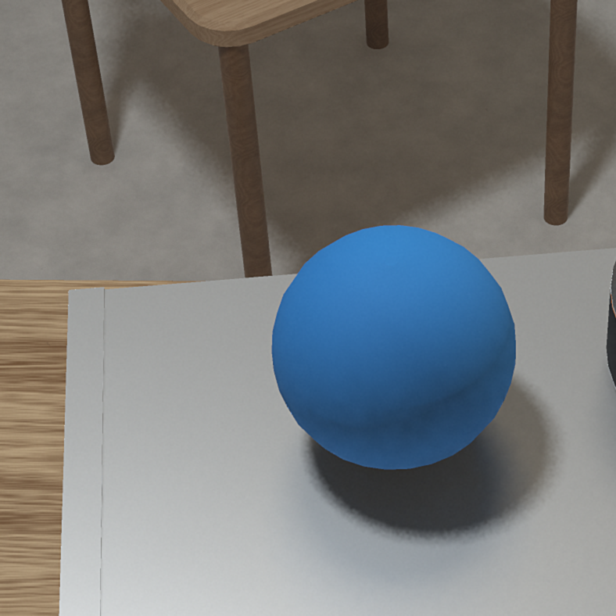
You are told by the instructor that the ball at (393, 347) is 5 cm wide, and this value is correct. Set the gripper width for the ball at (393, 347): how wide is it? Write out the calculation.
Physical size = 5.0 cm (your figure)
So the width is 5.0 cm.
